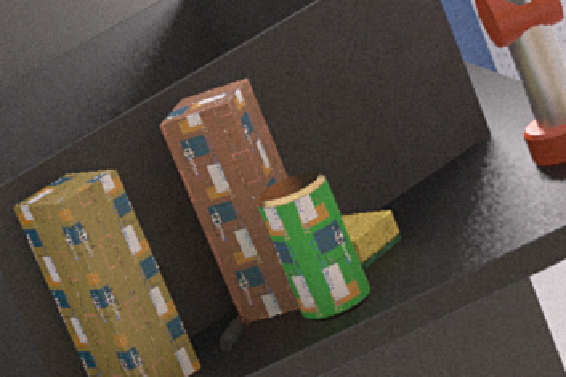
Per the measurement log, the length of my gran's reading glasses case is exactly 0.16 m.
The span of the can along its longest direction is 0.13 m.
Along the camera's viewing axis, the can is 1.88 m out.
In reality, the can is 0.06 m wide.
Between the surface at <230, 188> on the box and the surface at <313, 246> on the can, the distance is 0.11 m.
